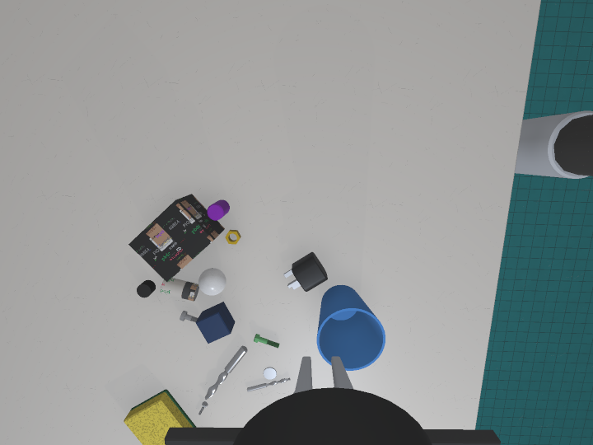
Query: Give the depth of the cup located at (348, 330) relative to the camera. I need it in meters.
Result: Around 0.503 m
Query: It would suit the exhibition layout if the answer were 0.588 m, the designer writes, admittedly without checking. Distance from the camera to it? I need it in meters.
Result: Around 0.503 m
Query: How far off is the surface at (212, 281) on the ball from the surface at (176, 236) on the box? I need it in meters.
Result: Around 0.086 m
